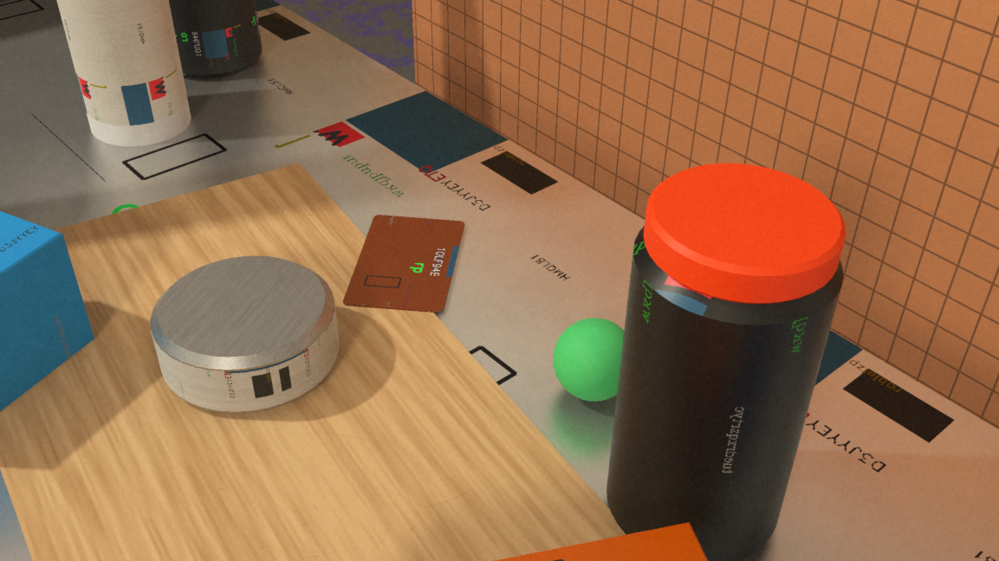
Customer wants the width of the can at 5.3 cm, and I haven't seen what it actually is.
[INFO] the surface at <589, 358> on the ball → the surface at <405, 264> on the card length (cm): 15
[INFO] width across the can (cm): 8.2
